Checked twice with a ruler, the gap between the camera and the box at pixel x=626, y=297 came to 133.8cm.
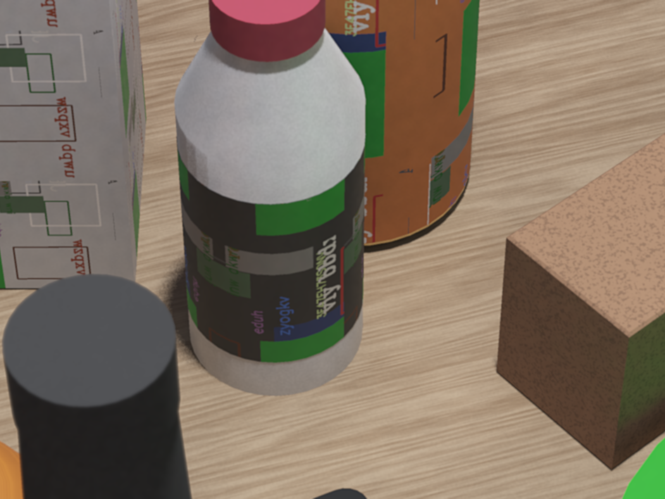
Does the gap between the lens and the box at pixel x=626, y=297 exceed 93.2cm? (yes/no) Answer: Yes.
